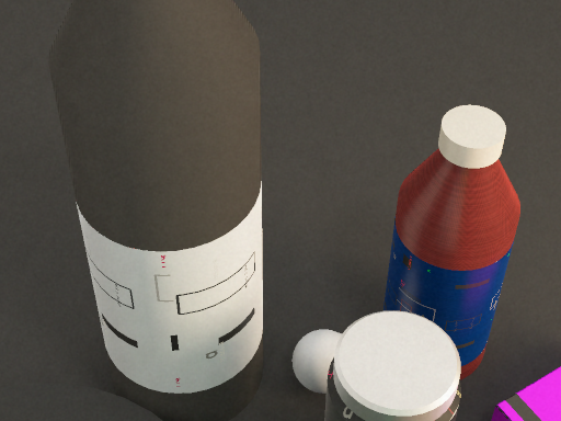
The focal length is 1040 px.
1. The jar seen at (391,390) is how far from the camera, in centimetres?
45.8 cm
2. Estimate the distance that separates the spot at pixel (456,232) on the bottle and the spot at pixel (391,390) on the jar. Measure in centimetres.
9 cm
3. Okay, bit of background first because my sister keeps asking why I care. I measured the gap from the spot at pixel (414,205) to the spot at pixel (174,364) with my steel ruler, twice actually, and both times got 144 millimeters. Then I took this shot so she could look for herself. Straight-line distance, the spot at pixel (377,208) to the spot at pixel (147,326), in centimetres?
23.2 cm
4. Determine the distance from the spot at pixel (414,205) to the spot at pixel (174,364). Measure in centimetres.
14.4 cm
